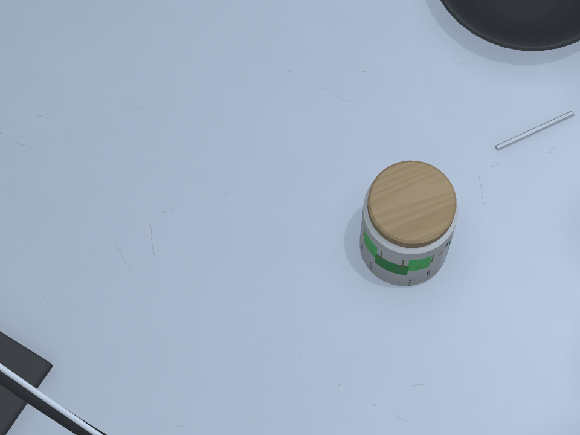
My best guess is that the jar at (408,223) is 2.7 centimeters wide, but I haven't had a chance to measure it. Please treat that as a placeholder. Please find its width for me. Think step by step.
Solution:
Depth ≈ 121.5 cm
Edges: (362, 214), (453, 232)
Apparent size = √((453 - 362)² + (232 - 214)²) = 93 px
Focal length ≈ 1470 px
Real size = depth · apparent size / focal length = 121.5 · 93 / 1470 = 7.7 cm
